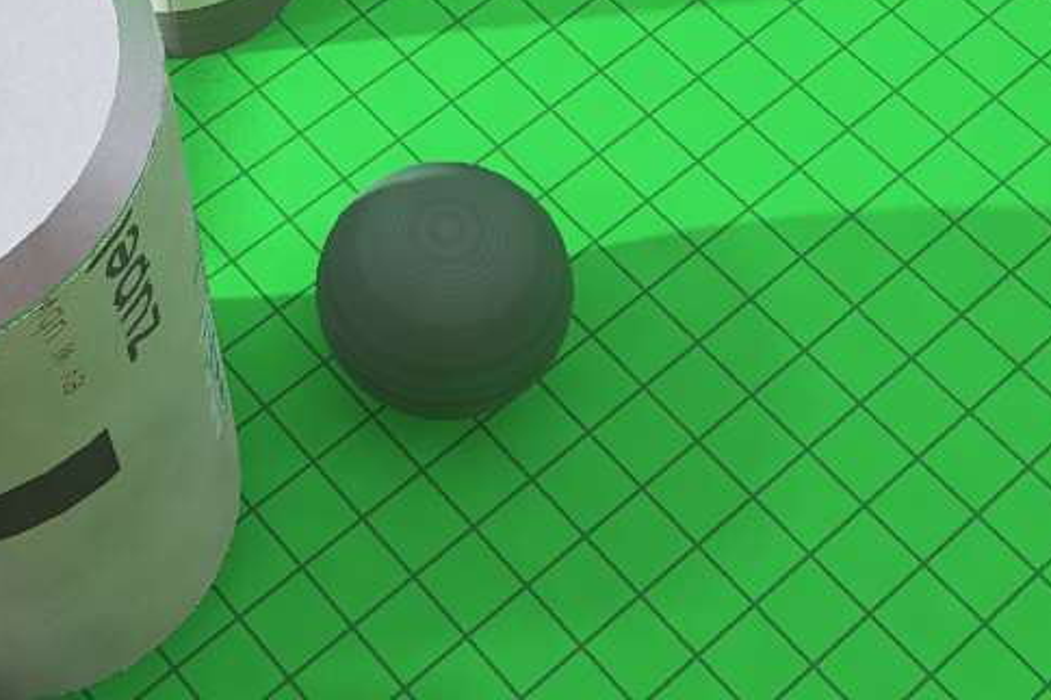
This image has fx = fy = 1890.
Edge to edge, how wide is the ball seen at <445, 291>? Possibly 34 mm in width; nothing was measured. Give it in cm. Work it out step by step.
Distance: about 28.2 cm
Endpoints: (317, 290), (573, 290)
Apparent size = 573 - 317 = 256 px
Physical size = distance * apparent size / focal length = 28.2 * 256 / 1890 = 3.8 cm
